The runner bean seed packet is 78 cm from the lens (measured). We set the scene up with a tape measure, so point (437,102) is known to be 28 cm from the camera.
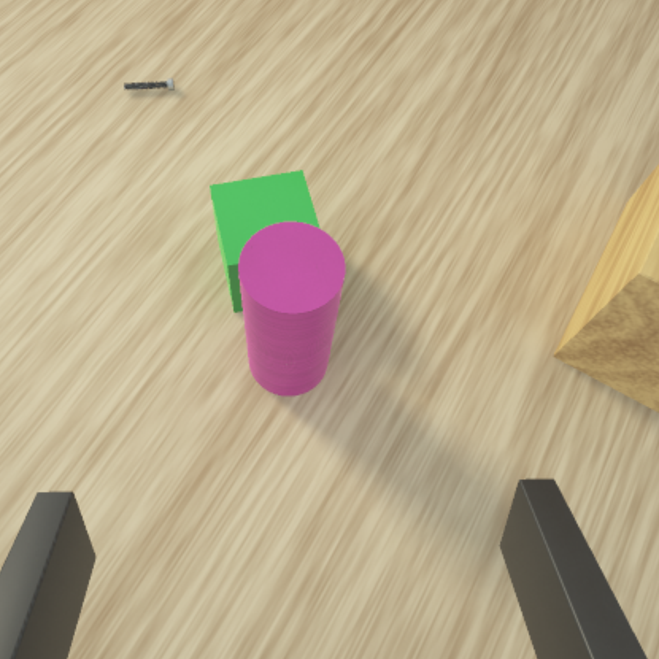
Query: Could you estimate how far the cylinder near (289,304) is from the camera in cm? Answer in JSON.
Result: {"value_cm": 15.9}
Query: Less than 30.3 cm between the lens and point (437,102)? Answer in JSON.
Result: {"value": true}
